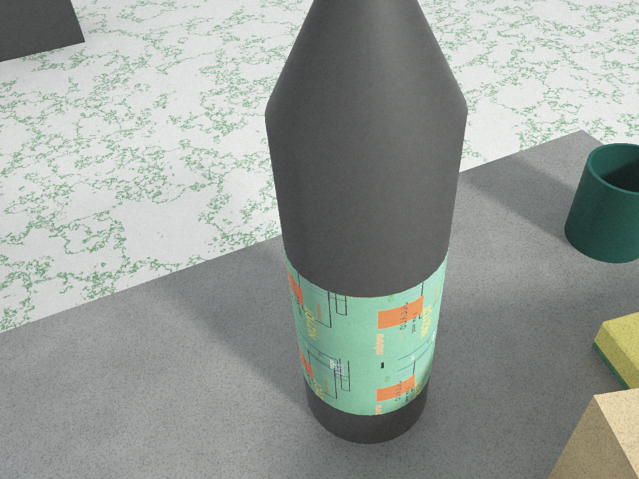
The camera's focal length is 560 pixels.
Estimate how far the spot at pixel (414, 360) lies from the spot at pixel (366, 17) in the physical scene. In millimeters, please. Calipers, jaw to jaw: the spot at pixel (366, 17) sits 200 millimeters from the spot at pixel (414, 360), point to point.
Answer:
200 millimeters
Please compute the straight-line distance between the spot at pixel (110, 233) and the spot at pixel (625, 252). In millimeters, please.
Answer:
1528 millimeters
